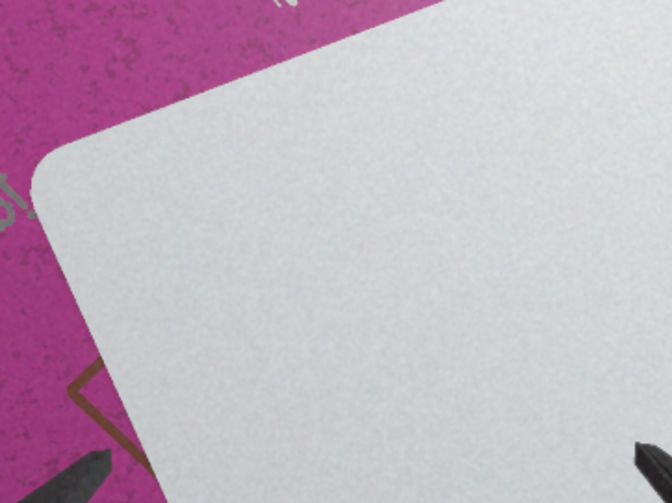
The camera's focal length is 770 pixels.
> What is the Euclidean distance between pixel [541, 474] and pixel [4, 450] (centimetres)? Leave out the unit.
18.8
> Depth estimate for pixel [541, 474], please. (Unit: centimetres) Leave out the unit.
27.2
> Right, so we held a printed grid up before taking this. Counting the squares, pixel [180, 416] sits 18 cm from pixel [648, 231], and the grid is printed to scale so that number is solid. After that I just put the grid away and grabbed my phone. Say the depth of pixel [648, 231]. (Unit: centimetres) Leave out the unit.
26.8
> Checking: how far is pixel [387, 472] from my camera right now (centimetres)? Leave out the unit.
28
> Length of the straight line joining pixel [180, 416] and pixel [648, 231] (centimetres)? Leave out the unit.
18
